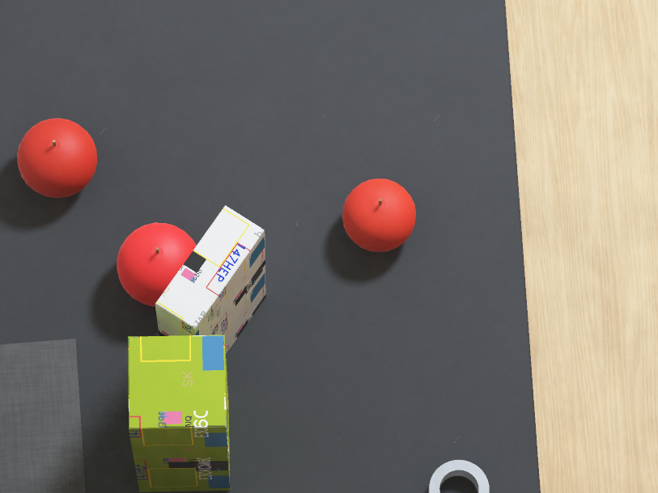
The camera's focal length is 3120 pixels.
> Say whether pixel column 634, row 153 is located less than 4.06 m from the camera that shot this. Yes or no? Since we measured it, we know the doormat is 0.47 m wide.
yes
